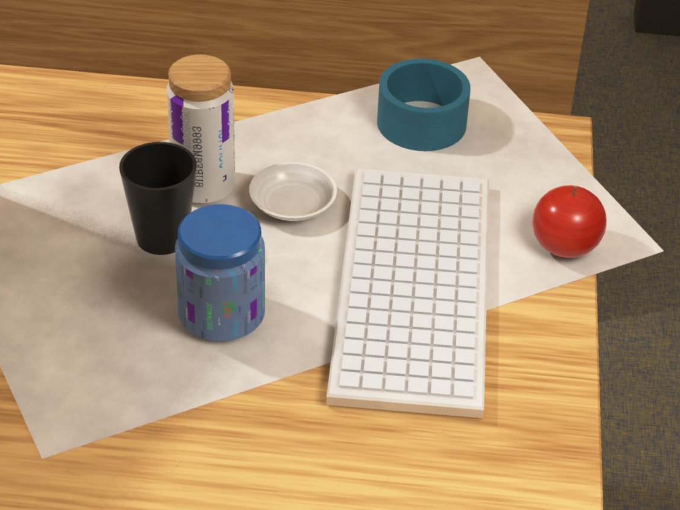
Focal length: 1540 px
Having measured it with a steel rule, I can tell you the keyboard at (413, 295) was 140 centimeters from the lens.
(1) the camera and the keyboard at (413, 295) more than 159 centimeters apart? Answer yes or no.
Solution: no
